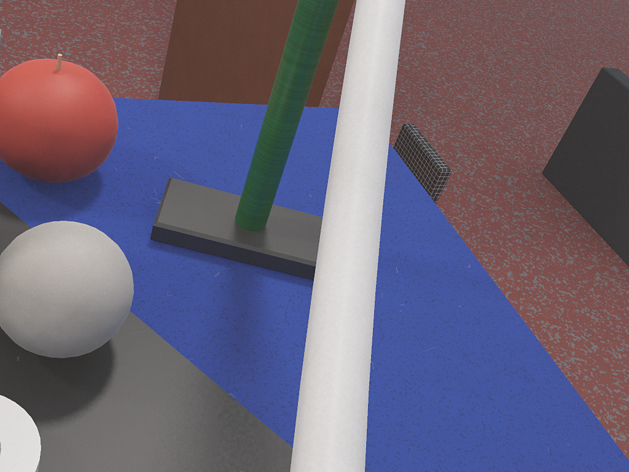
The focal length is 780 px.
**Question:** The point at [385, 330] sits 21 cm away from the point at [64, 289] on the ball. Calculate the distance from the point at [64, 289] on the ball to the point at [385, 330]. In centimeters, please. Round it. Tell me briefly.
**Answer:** 21 cm, as you mentioned.

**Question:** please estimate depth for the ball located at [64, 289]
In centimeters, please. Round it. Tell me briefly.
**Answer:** Depth: 36 cm.

